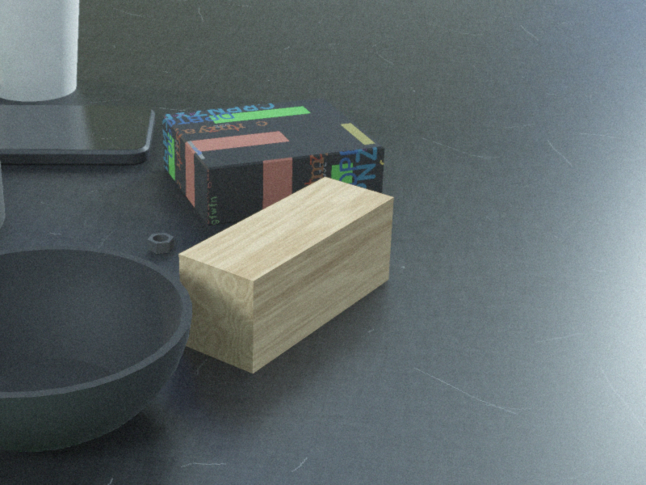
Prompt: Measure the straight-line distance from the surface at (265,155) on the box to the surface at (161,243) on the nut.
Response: Measured in 3D, the distance from the surface at (265,155) on the box to the surface at (161,243) on the nut is 0.065 m.

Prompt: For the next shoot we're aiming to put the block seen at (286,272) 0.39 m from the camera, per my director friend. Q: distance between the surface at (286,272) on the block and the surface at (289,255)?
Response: Straight-line distance, the surface at (286,272) on the block to the surface at (289,255): 0.007 m.

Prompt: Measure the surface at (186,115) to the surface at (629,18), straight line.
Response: In the real scene, the surface at (186,115) and the surface at (629,18) are separated by 0.431 m, point to point.

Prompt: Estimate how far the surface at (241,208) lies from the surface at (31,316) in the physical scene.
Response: In the real scene, the surface at (31,316) and the surface at (241,208) are separated by 0.134 m, point to point.

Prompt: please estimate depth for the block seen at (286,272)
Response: The block seen at (286,272) has a depth from the camera of 0.411 m.

